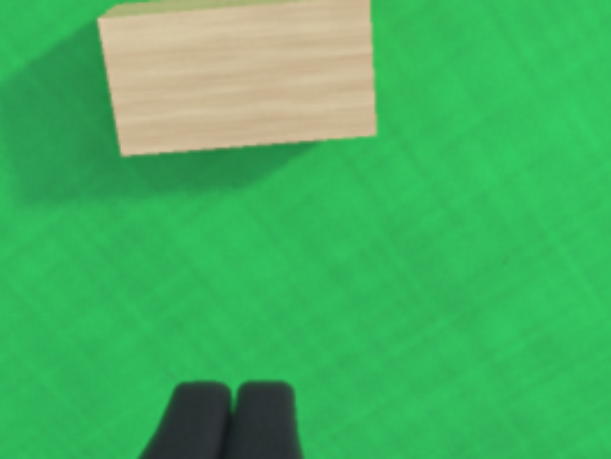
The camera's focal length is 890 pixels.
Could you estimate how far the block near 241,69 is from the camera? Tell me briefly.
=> Somewhere near 14.8 centimeters.
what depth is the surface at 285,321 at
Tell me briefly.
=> I'd estimate 18.5 centimeters.
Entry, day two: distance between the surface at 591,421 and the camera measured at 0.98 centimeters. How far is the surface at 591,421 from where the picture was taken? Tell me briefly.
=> That 0.98 centimeters doesn't fit this picture. I'd estimate 19.4 centimeters.
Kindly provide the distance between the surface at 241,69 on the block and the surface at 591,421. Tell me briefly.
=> roughly 11.1 centimeters
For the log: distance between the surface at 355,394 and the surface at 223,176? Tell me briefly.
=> Around 5.7 centimeters, point to point.
